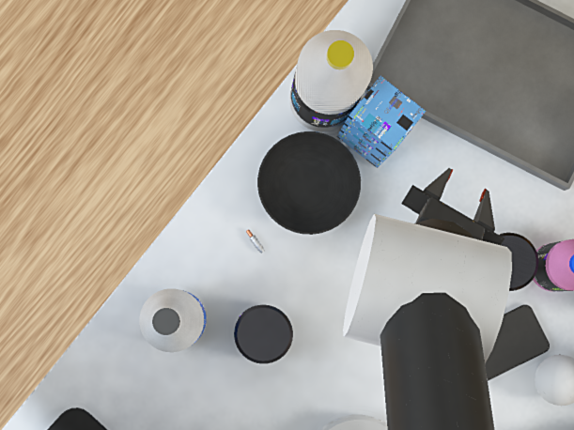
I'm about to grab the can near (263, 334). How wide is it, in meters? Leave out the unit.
0.07
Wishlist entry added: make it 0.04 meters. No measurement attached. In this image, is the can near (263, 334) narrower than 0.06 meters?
No
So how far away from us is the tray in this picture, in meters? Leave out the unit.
1.72
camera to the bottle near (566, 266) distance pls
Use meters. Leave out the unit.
1.57
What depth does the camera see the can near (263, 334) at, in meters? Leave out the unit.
1.59
